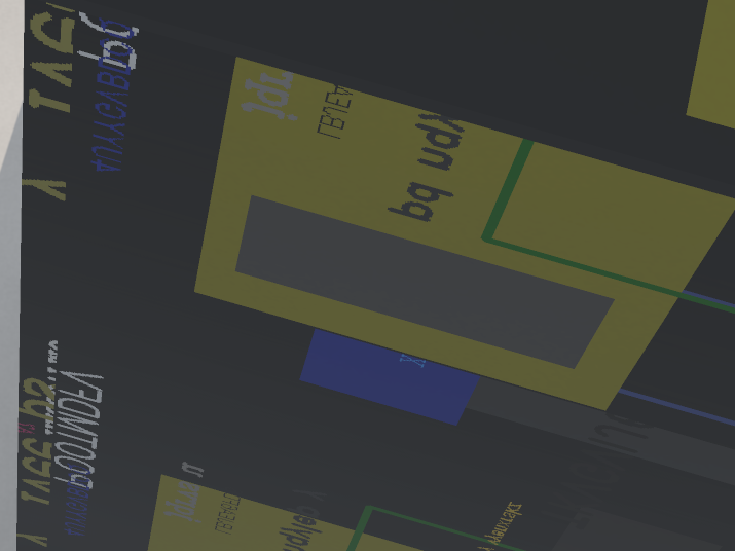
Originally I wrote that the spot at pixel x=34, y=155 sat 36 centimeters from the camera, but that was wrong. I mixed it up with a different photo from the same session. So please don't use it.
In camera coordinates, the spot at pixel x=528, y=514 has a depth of 25.3 centimeters.
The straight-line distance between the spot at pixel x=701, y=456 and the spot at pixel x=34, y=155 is 8 centimeters.
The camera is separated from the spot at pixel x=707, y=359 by 21 centimeters.
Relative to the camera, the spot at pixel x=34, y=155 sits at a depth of 20.6 centimeters.
